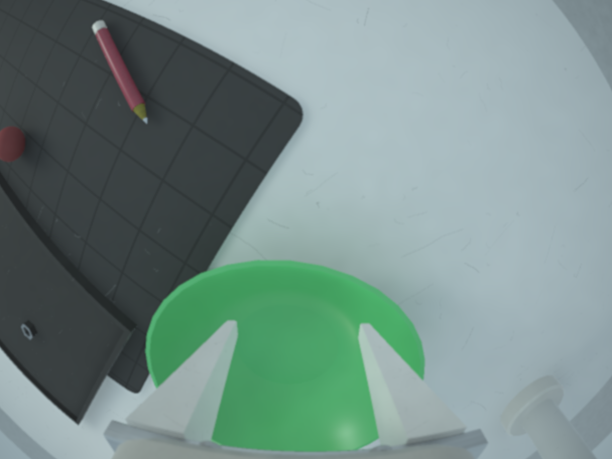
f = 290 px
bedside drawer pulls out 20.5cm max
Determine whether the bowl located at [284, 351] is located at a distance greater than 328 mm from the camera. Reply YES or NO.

NO

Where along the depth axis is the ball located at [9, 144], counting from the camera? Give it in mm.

151 mm

